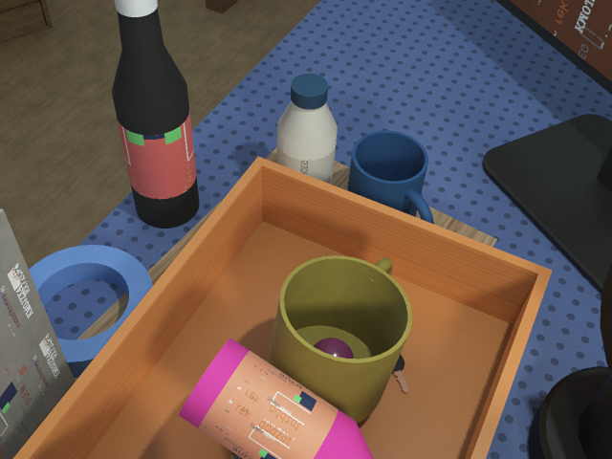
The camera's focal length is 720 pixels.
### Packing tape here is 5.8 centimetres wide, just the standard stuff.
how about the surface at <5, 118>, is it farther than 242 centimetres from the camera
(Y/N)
N.

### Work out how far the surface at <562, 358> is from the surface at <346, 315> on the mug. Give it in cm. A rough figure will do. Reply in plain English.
roughly 19 centimetres

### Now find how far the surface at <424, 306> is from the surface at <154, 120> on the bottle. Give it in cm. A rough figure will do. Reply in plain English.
That's roughly 27 centimetres.

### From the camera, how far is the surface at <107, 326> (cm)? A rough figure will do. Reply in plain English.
I'd estimate 59 centimetres.

